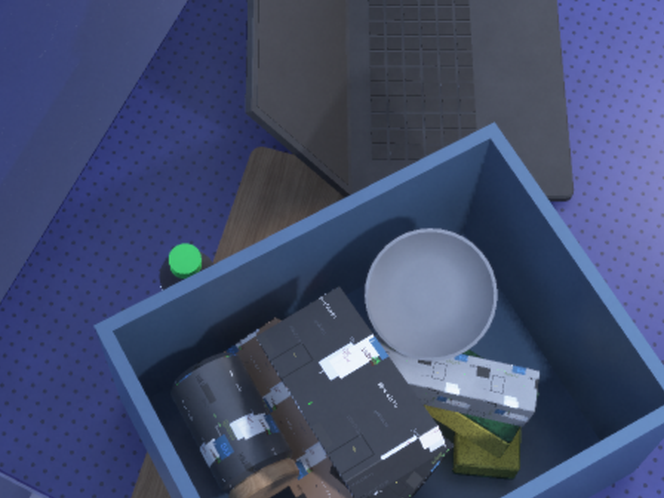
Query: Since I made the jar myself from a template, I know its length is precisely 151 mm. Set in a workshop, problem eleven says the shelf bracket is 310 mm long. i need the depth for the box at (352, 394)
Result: 1361 mm
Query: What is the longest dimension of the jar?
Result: 151 mm
